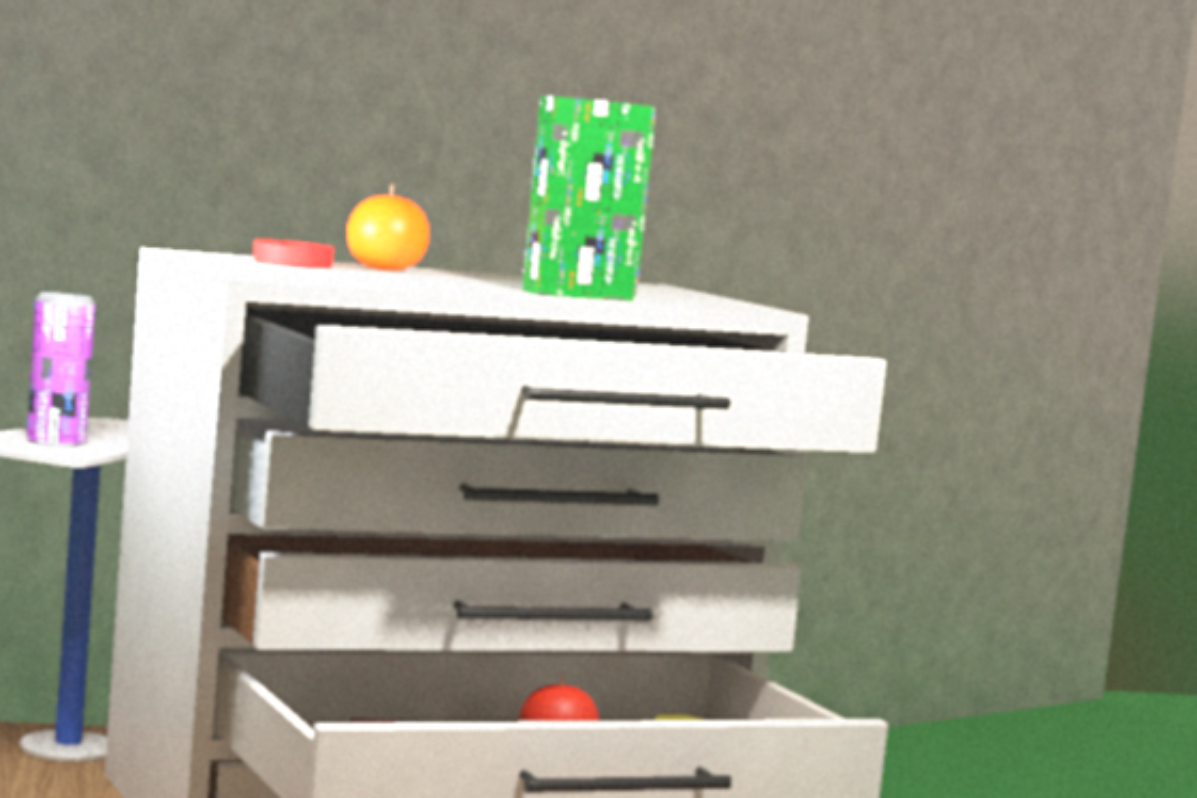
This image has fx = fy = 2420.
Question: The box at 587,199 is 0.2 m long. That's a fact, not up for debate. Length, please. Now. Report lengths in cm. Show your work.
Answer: Real span: about 20.0 cm (as stated)
Answer: 20.0 cm
